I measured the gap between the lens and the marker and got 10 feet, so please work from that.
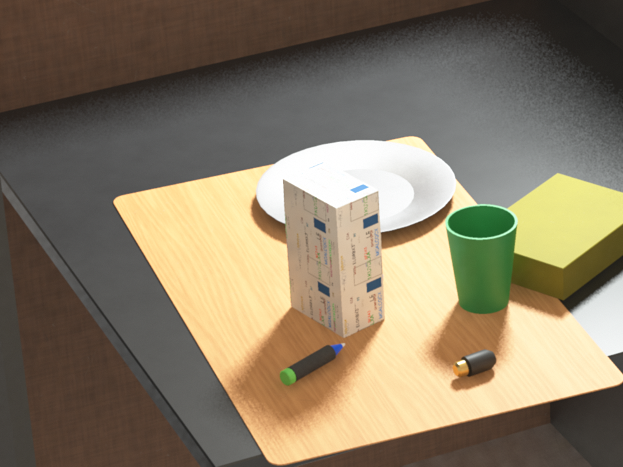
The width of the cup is 0.2 feet.
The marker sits 10 feet from the camera.
